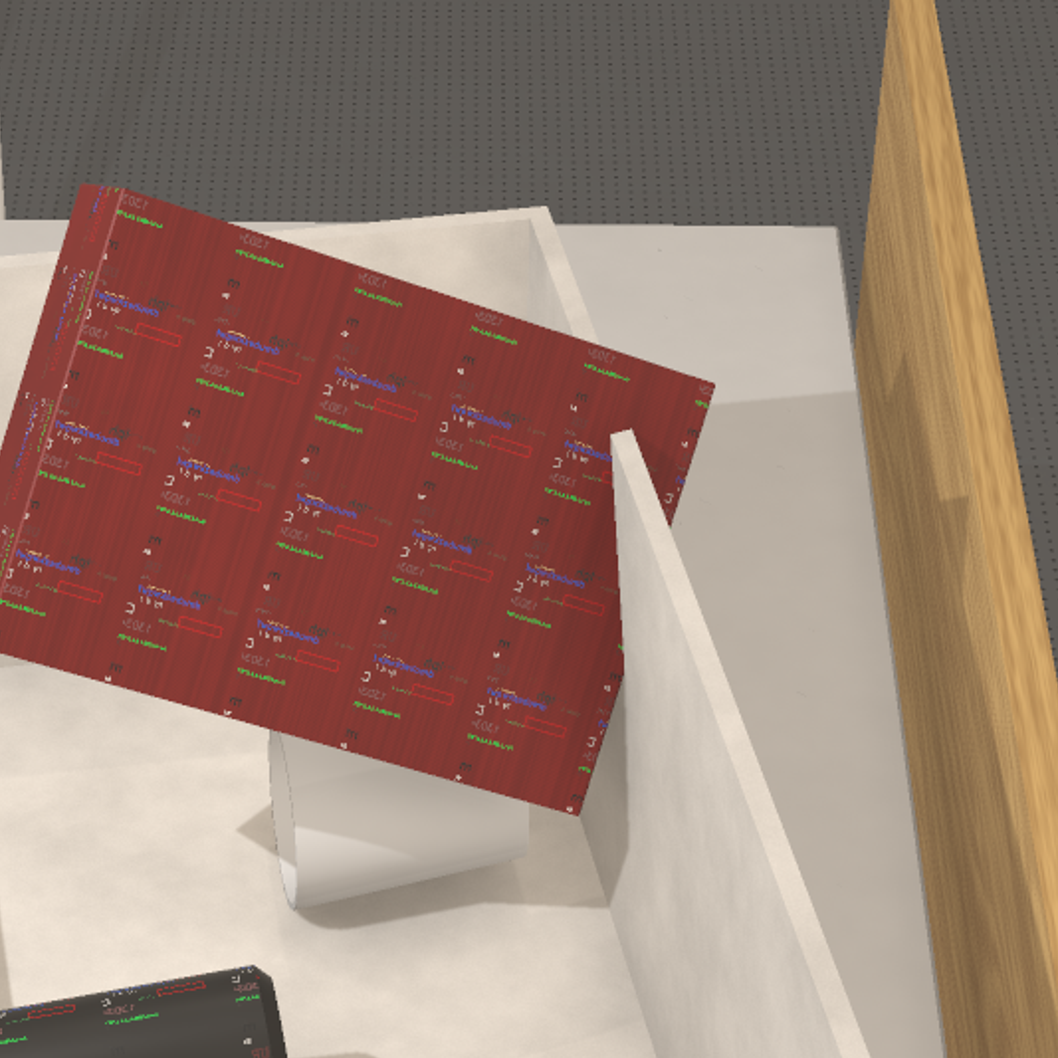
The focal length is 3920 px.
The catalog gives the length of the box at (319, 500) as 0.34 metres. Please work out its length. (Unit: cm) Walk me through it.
Real size = 34.0 cm (as stated)
No estimate is needed, so the answer is 34.0 cm.
